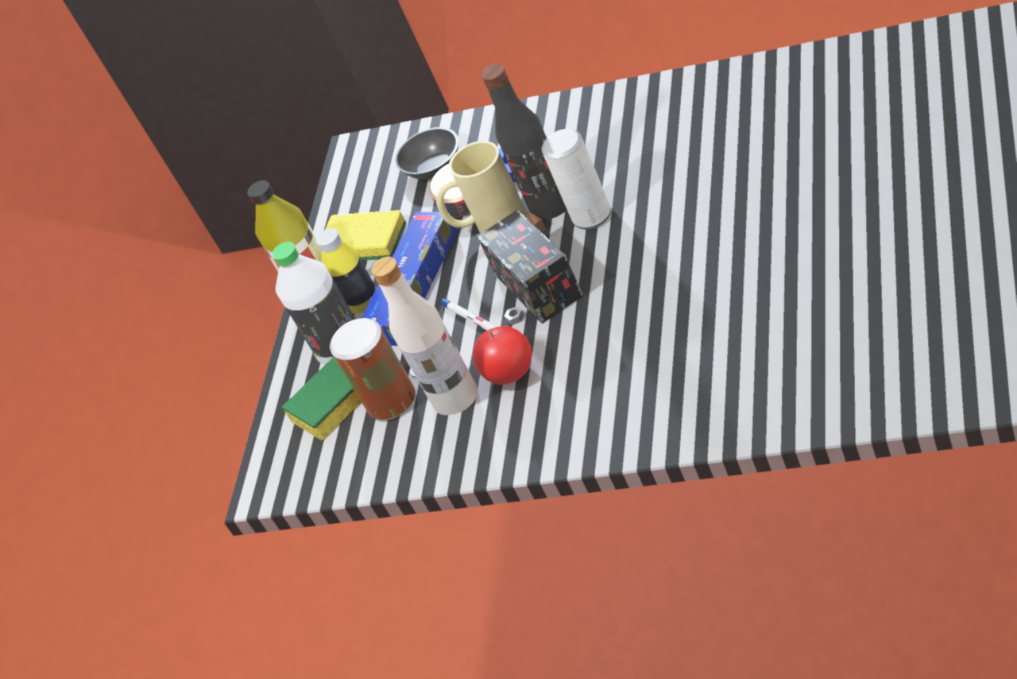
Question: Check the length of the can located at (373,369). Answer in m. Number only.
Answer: 0.13

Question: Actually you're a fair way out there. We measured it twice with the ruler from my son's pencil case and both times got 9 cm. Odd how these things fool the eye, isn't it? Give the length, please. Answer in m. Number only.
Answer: 0.09

